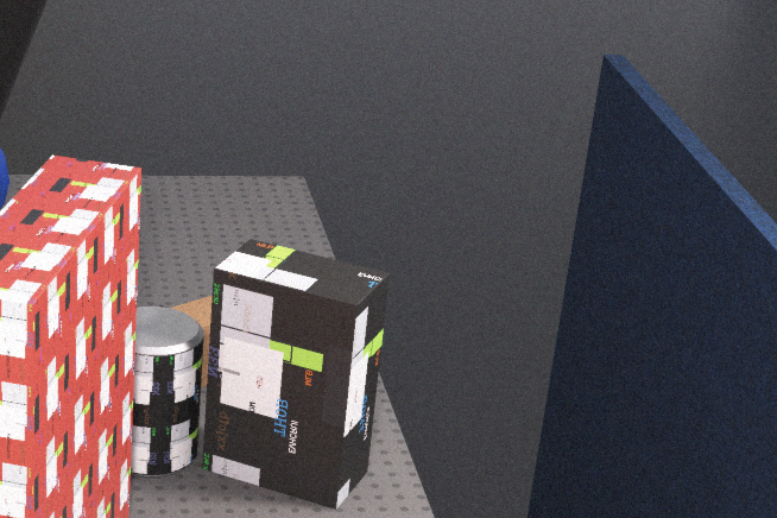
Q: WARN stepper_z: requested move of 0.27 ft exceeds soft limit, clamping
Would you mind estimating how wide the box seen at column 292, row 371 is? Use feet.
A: 0.4 ft
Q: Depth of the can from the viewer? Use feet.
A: 4.3 ft
